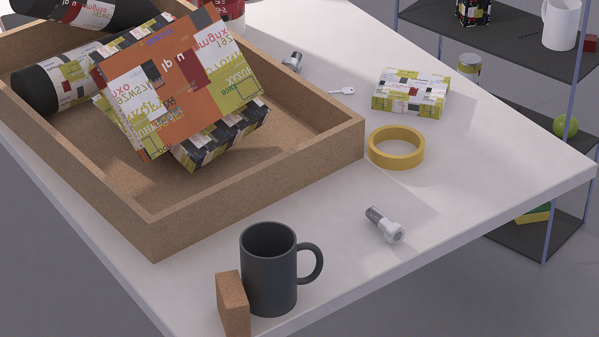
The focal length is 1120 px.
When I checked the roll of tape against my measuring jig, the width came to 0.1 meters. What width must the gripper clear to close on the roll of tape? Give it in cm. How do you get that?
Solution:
Physical span ≈ 10.0 cm (your figure)
Answer: 10.0 cm
